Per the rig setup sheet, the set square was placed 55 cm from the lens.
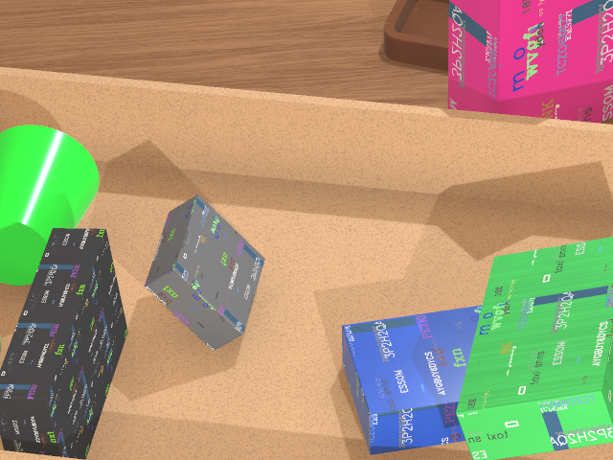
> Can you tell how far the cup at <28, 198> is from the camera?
223 cm.
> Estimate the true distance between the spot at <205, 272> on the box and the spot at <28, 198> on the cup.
14 cm.
